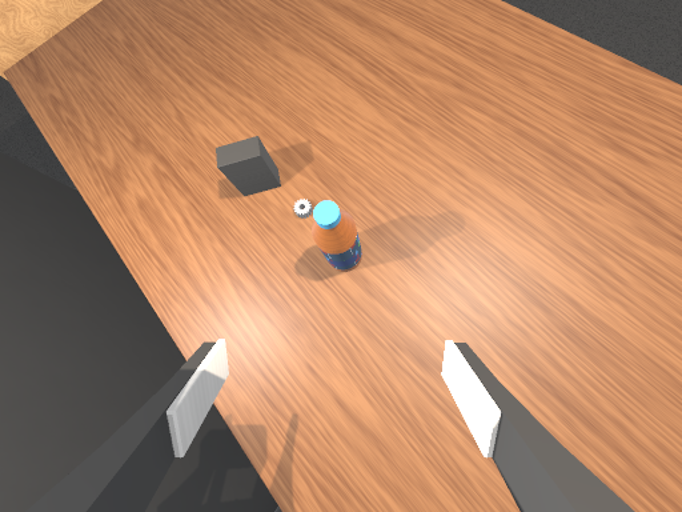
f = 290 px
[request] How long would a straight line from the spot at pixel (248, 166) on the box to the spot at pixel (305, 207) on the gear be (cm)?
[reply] 11.2 cm.
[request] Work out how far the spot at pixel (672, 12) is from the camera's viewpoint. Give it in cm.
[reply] 154.3 cm.
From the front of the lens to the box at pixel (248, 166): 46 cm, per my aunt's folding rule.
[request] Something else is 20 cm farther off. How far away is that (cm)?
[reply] 66 cm.
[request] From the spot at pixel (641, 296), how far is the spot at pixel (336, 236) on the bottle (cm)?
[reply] 42.7 cm.
